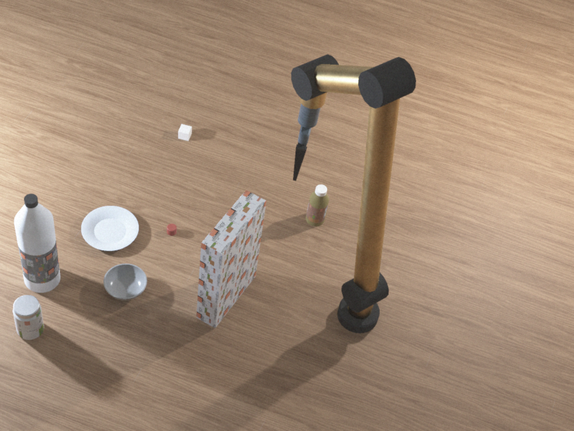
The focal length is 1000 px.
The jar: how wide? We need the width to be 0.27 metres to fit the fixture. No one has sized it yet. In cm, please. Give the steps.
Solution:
Depth ≈ 231.0 cm
Opposite edges: (14, 319), (42, 315)
Apparent size = √((42 - 14)² + (319 - 315)²) = 28 px
Real size = depth · apparent size / focal length = 231.0 · 28 / 1000 = 6.5 cm
